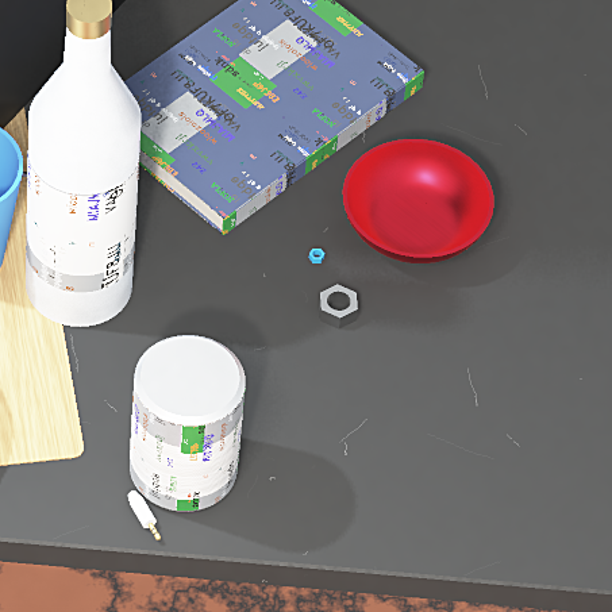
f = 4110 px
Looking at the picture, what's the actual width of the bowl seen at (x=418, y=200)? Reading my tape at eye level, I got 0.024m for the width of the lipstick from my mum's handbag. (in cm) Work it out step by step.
Distance ≈ 293.8 cm
Edges: (343, 201), (493, 201)
Size in the image = 493 - 343 = 150 px
Real size = distance * size in the image / focal length = 293.8 * 150 / 4110 = 10.7 cm
